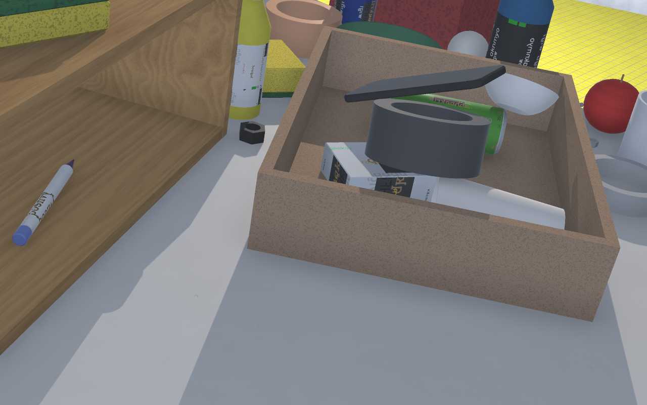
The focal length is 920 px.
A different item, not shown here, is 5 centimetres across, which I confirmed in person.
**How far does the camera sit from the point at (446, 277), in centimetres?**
77.8

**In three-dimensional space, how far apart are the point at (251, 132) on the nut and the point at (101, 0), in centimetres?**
30.8

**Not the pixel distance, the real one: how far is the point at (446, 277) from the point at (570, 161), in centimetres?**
24.8

